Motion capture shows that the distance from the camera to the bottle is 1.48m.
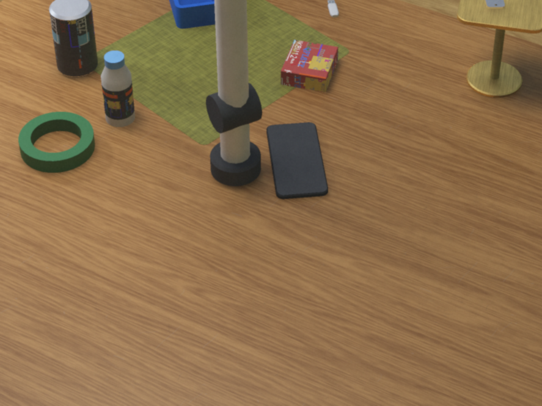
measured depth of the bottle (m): 1.48
